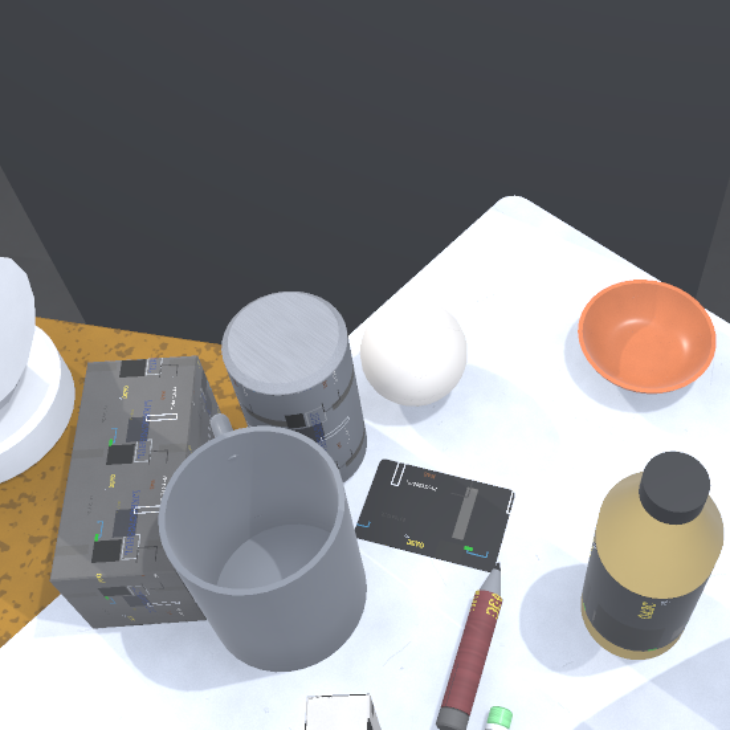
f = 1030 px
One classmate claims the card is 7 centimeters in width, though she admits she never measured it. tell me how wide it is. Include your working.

Depth ≈ 61.5 cm
Endpoints: (424, 555), (444, 474)
Span in pixels = √((444 − 424)² + (555 − 474)²) = 83 px
Real span = depth × span in pixels / focal length = 61.5 × 83 / 1030 = 5.0 cm
